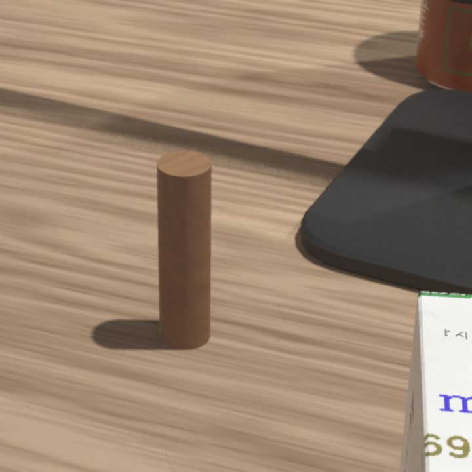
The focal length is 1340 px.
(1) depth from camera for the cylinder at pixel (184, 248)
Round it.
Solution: 48 cm
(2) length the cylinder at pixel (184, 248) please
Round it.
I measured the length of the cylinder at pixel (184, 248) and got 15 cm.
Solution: 15 cm
